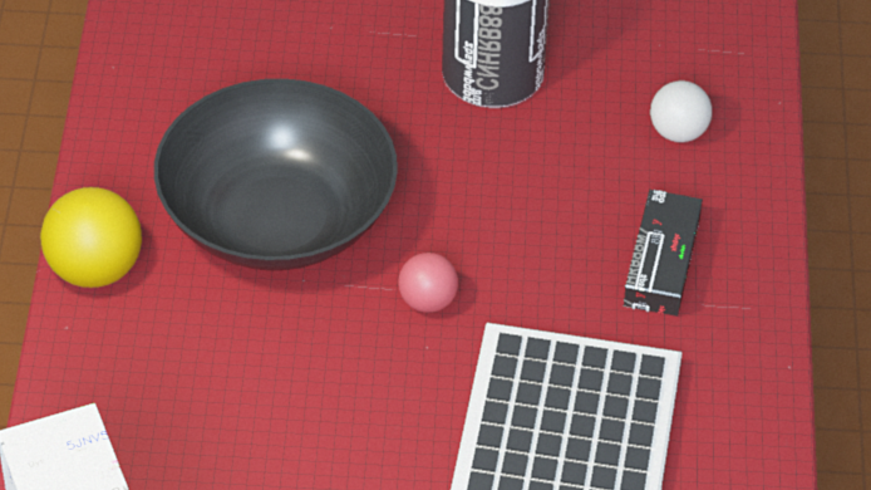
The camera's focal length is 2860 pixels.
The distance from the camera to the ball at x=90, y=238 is 187 cm.
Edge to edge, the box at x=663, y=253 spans 4 cm.
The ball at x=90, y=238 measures 6 cm across.
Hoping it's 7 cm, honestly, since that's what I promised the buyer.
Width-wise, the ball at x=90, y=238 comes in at 6 cm.
